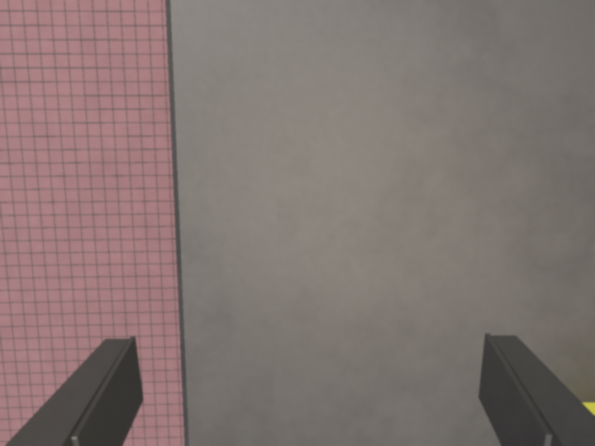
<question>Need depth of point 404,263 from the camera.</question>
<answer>~188 millimetres</answer>
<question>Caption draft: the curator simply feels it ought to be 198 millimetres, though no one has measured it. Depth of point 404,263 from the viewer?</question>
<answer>~188 millimetres</answer>
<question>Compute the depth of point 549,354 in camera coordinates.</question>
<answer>~196 millimetres</answer>
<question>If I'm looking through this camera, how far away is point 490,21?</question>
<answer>~175 millimetres</answer>
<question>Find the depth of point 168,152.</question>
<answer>~915 millimetres</answer>
